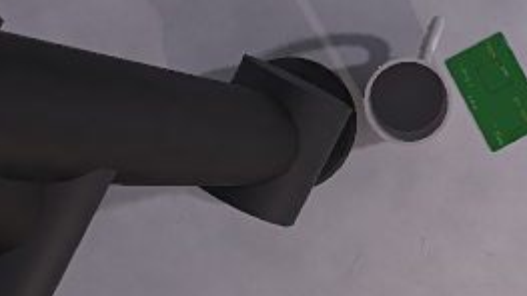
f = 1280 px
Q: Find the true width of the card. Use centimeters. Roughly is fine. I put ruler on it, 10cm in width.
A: 10cm wide.
